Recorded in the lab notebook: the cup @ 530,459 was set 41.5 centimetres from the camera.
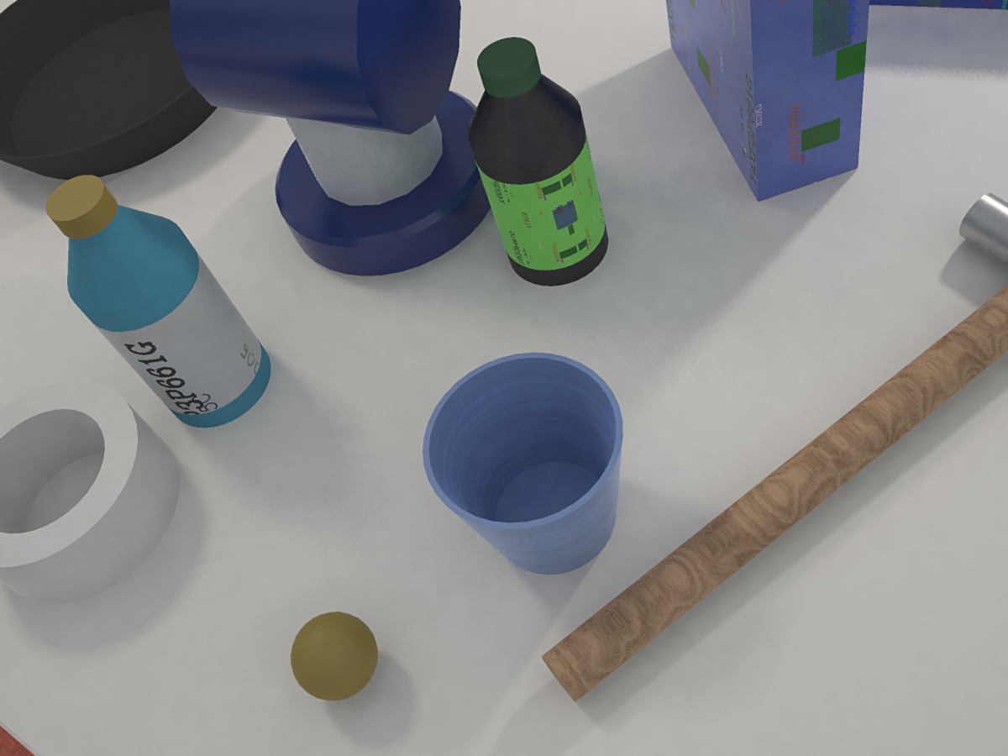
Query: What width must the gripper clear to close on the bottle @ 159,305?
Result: 4.9 centimetres.
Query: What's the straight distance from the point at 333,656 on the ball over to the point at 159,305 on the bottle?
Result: 15.1 centimetres.
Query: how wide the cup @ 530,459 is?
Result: 6.8 centimetres.
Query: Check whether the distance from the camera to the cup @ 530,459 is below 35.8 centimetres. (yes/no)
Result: No.
